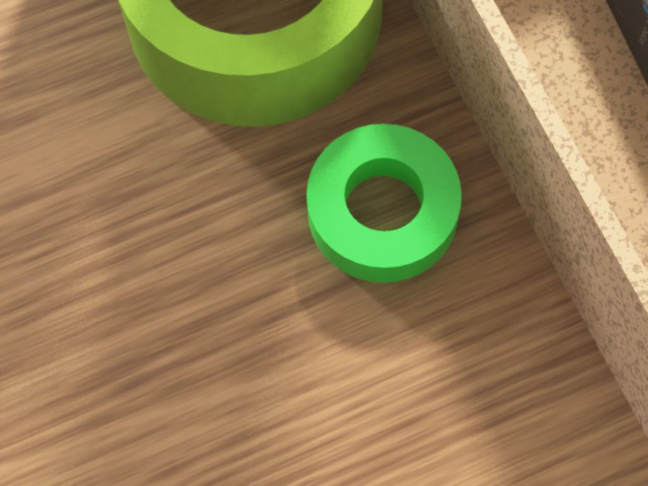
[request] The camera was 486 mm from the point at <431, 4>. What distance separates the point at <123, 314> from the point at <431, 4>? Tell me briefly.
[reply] Straight line: 149 mm.
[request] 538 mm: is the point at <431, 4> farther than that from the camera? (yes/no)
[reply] no
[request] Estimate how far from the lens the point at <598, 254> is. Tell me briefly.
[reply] The depth is 425 mm.
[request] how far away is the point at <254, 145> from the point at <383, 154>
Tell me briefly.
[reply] I get 48 mm.
